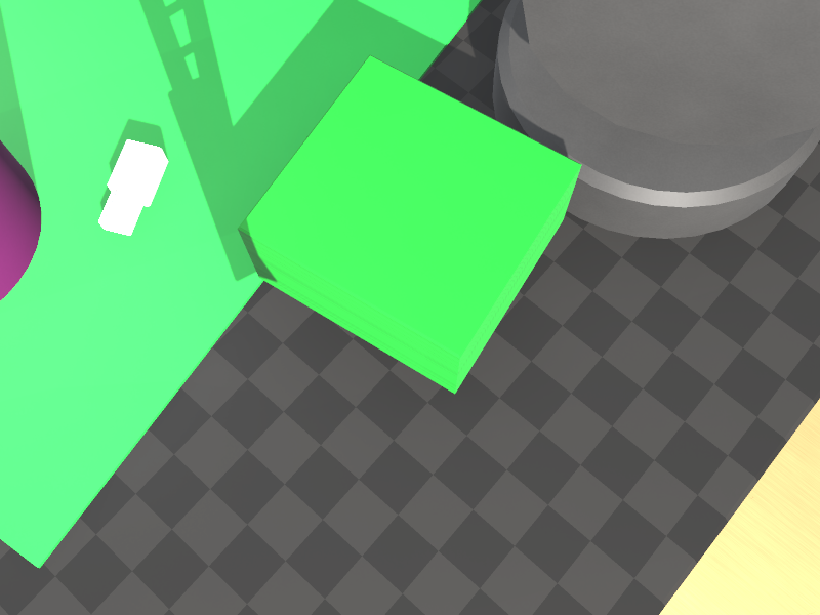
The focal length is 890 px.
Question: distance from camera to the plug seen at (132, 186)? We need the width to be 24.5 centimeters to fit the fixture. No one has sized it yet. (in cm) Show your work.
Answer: Actual size ≈ 1.7 cm
Endpoints: (110, 179), (152, 196)
Size in the image = √((152 - 110)² + (196 - 179)²) = 45 px
Depth = focal length · actual size / size in the image = 890 · 1.7 / 45 = 33.6 cm
